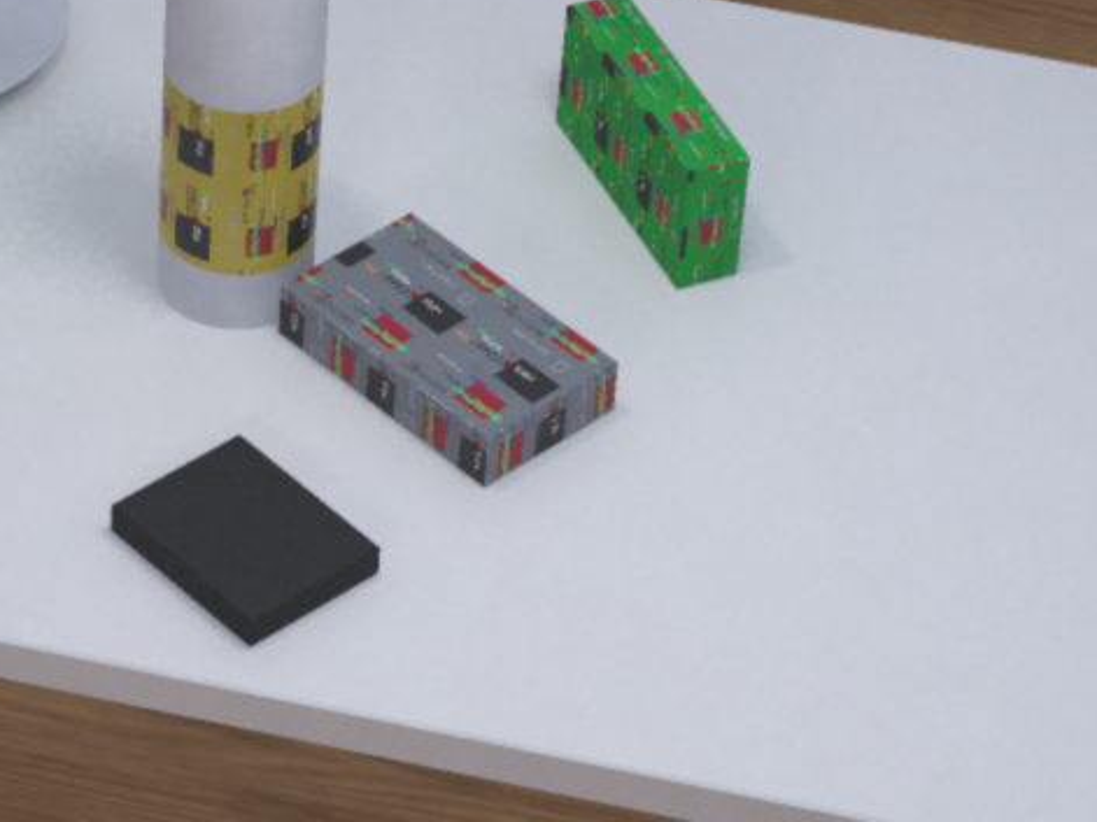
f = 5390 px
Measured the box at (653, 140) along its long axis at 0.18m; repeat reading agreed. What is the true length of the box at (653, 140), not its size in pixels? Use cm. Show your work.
Actual span = 18.0 cm, as given
Answer: 18.0 cm
